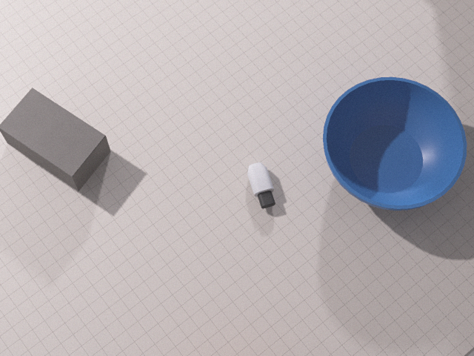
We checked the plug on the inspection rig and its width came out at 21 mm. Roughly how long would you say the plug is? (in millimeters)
48 mm

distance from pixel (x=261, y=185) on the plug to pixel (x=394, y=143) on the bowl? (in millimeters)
155 mm

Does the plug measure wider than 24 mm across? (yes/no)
no

